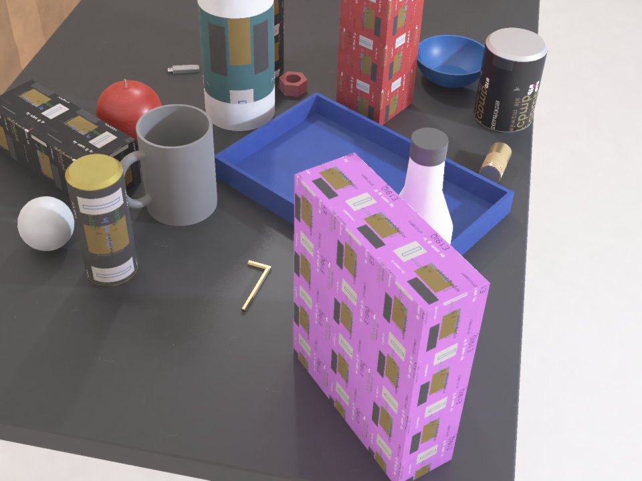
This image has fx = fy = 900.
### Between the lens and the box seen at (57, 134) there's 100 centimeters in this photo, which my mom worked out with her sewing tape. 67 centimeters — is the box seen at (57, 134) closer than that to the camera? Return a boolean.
false

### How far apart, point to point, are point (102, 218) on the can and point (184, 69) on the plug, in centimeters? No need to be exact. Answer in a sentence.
Going straight from point (102, 218) on the can to point (184, 69) on the plug covers 41 centimeters.

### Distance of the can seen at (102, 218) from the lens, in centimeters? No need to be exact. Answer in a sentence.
The camera depth at the can seen at (102, 218) is 85 centimeters.

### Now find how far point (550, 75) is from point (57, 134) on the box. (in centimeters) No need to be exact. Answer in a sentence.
A straight line from point (57, 134) on the box to point (550, 75) would be 226 centimeters long.

